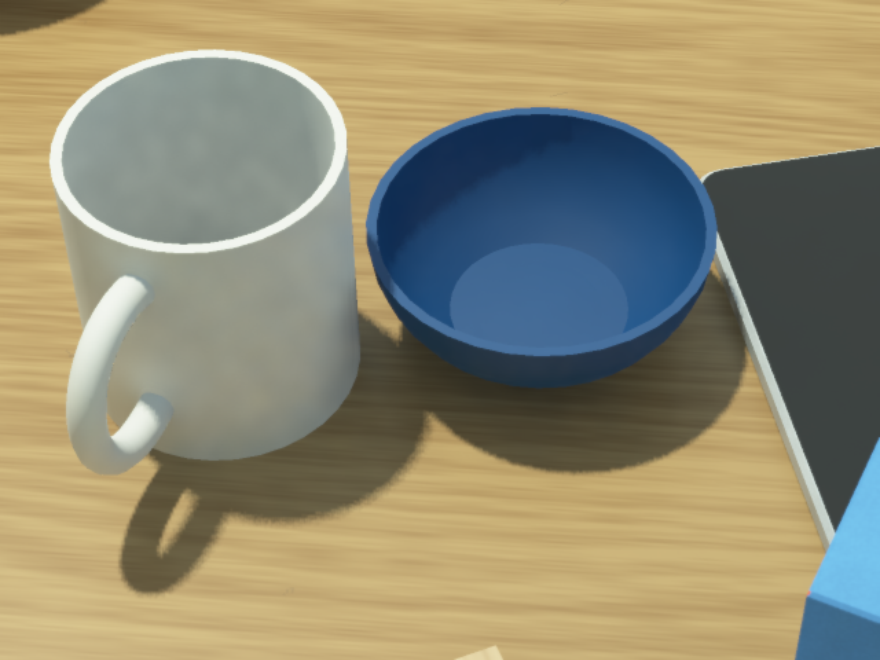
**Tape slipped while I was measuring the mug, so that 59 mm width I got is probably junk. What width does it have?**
75 mm

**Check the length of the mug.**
112 mm

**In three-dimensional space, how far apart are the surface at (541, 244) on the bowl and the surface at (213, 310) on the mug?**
130 mm

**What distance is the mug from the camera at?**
561 mm

